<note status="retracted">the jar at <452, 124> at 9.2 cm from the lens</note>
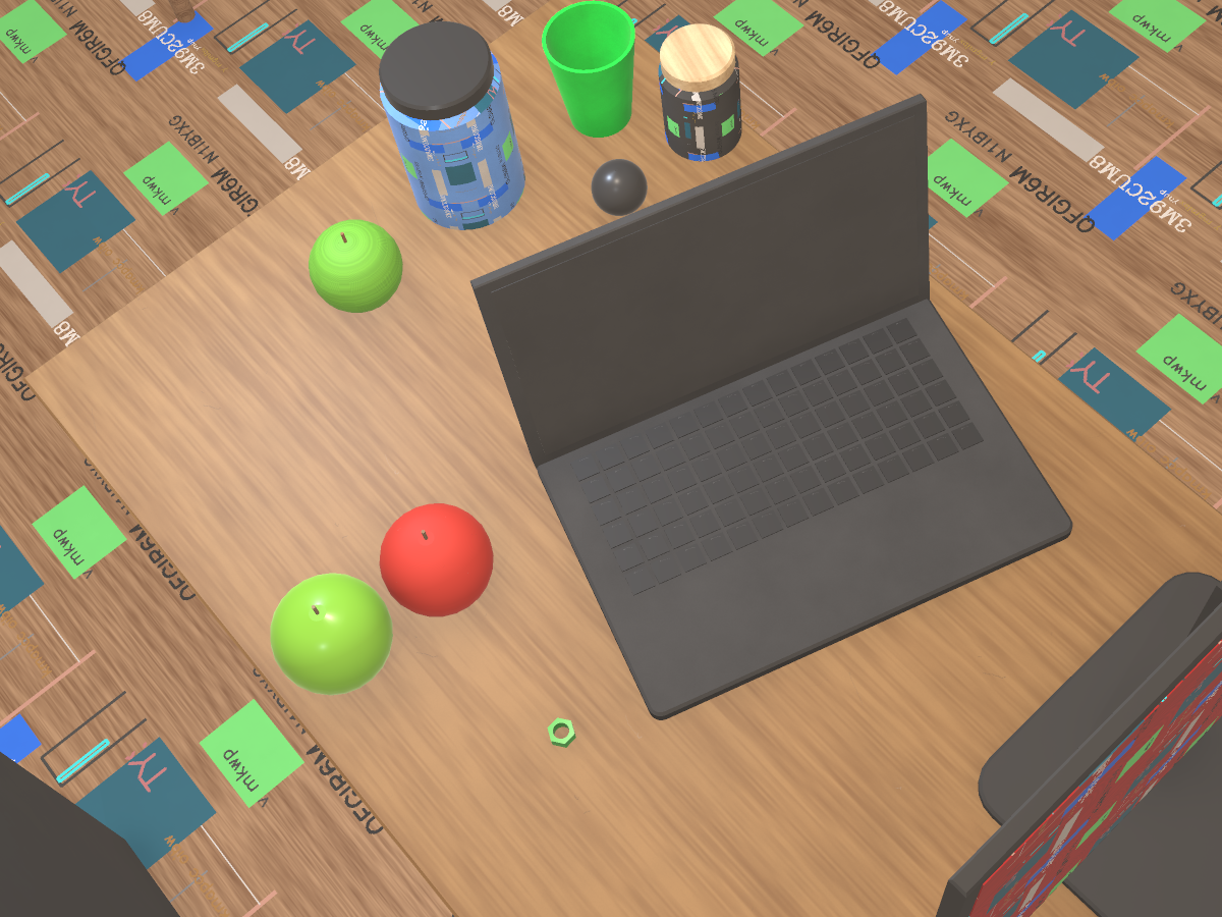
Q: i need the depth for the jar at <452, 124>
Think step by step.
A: Real span ≈ 8.5 cm
Edge pixels: (396, 144), (508, 107)
Apparent span = √((508 - 396)² + (144 - 107)²) = 118 px
Focal length ≈ 1640 px
Depth = focal length · real span / apparent span = 1640 · 8.5 / 118 = 118.1 cm
